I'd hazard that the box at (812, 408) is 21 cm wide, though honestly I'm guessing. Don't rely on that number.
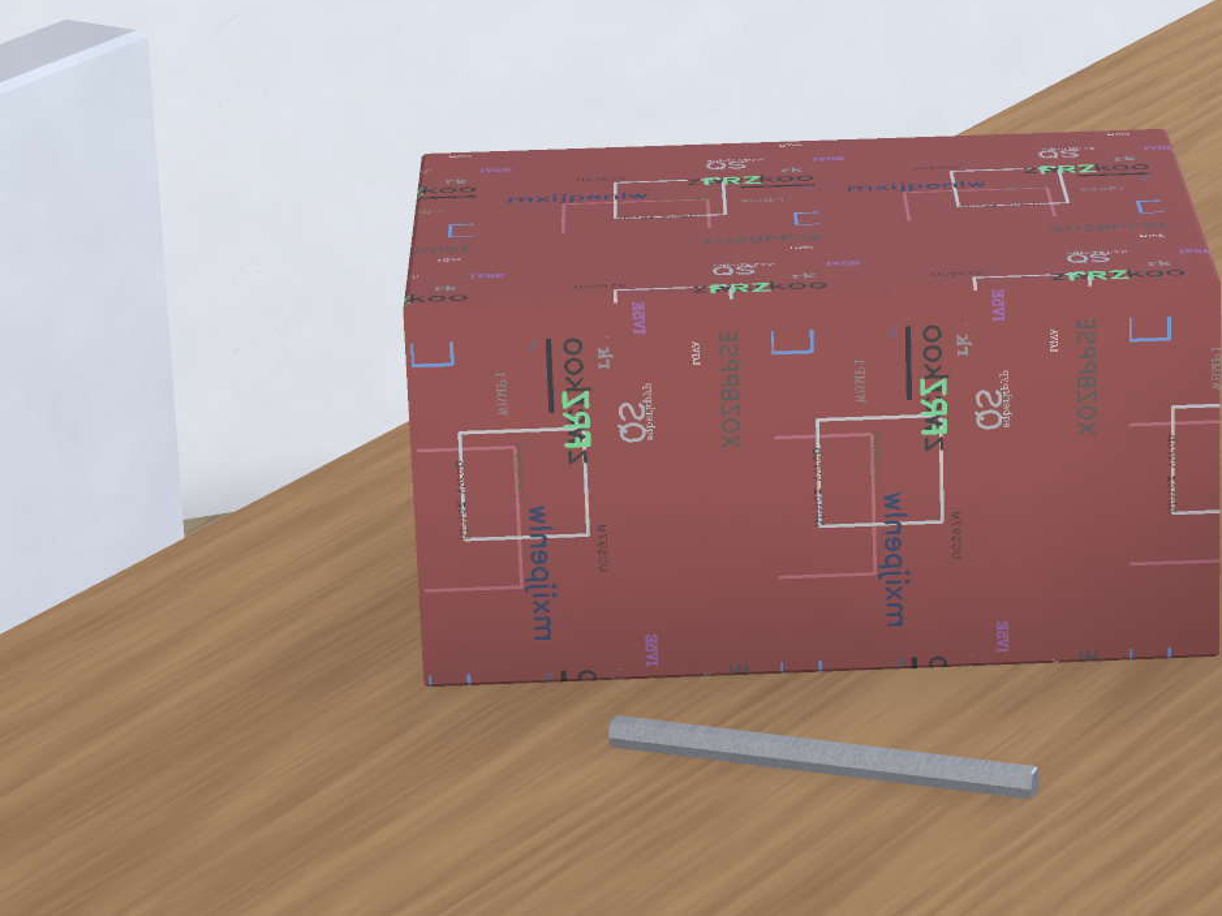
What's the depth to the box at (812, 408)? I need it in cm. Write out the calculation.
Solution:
True size ≈ 13.2 cm
Edge pixels: (409, 420), (1219, 389)
Apparent size = sqrt((1219 - 409)^2 + (420 - 389)^2) = 811 px
Focal length ≈ 5000 px
Distance from the camera = focal length * true size / apparent size = 5000 * 13.2 / 811 = 81.4 cm
